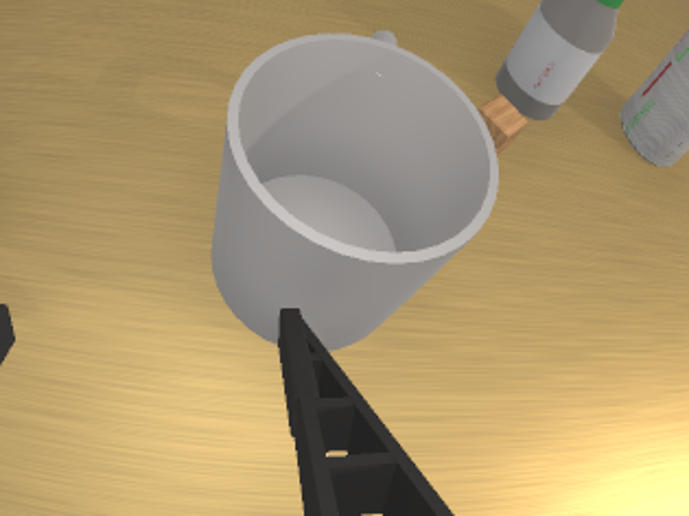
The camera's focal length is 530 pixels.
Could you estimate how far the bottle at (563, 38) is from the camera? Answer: roughly 0.246 metres
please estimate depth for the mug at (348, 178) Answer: roughly 0.229 metres
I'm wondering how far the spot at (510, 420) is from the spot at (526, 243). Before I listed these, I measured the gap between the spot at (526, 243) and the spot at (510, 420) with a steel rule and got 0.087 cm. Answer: About 0.087 metres, going by the photo. Is 0.087 cm a typo?
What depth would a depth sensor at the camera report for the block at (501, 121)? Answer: roughly 0.257 metres
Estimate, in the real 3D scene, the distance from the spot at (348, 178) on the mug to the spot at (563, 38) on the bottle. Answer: roughly 0.14 metres
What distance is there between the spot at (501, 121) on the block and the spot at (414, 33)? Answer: roughly 0.089 metres
